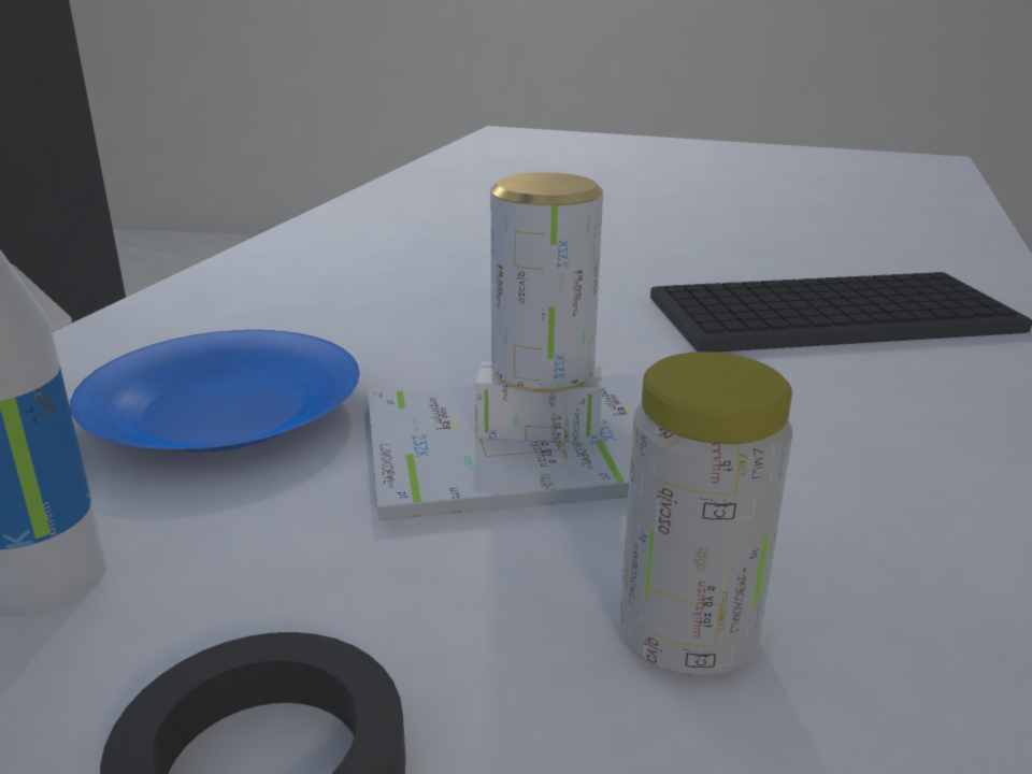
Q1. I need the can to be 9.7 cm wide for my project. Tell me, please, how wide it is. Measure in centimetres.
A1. approx. 6.3 cm

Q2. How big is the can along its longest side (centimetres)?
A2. approx. 13.1 cm

